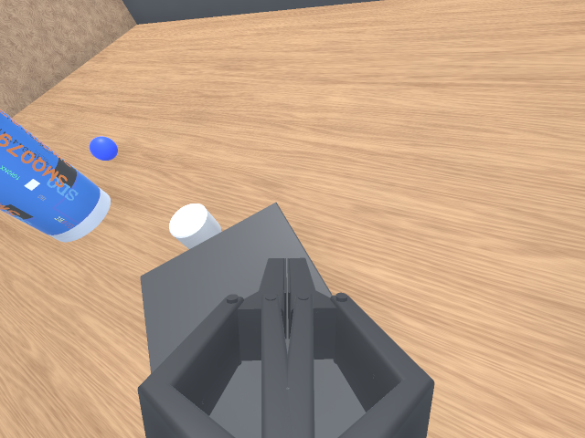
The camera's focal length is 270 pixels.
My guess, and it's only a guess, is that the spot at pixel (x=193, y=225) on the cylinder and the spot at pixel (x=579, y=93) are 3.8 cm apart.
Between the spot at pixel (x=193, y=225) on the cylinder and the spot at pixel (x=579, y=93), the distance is 34.9 cm.
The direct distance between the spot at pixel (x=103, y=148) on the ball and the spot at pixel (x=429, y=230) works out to 37.9 cm.
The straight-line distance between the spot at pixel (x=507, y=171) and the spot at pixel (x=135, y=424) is 32 cm.
